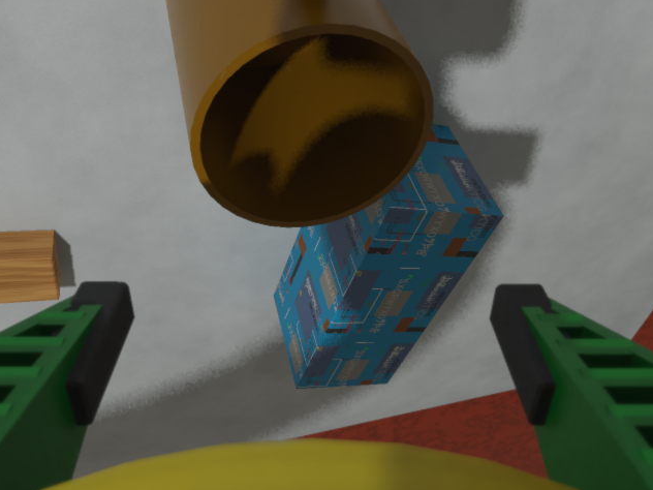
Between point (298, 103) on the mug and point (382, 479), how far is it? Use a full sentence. As the crow flies, point (298, 103) on the mug to point (382, 479) is 25.1 centimeters.
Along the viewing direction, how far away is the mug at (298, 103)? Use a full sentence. The mug at (298, 103) sits 27.5 centimeters from the camera.
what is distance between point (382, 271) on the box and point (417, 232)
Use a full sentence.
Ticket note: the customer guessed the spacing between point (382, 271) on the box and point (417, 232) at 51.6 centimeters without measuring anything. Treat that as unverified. A string stretched from point (382, 271) on the box to point (417, 232) would measure 3 centimeters.
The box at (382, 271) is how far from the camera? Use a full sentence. The distance from the camera to the box at (382, 271) is 31.8 centimeters.
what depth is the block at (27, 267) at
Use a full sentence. Along the camera's viewing axis, the block at (27, 267) is 32.9 centimeters out.
